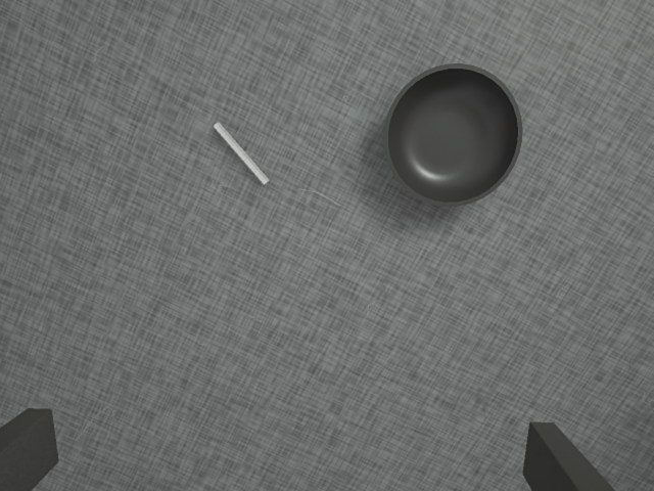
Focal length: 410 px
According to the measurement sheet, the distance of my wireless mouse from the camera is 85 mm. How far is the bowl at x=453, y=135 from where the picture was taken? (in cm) 28.9 cm
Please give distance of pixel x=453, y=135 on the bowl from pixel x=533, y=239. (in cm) 10.2 cm
